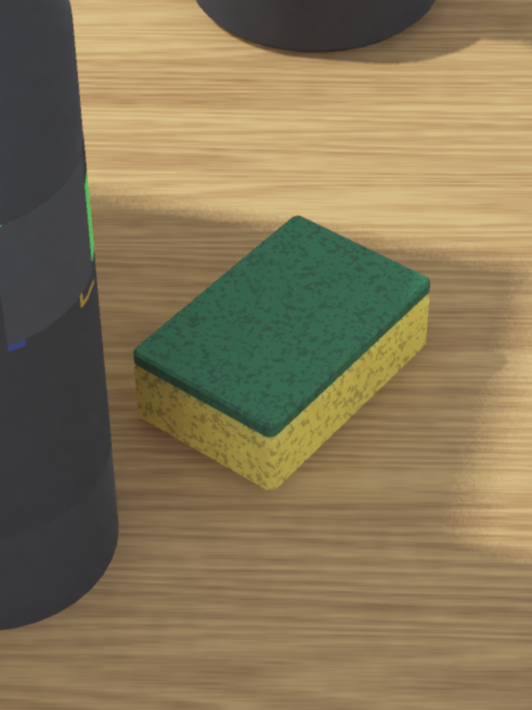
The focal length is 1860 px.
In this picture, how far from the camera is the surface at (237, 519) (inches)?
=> 22.9 inches
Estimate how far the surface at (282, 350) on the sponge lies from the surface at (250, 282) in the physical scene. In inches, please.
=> 1.4 inches
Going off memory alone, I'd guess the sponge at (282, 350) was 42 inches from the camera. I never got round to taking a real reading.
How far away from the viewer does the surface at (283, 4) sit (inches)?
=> 29.4 inches
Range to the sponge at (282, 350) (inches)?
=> 23.3 inches
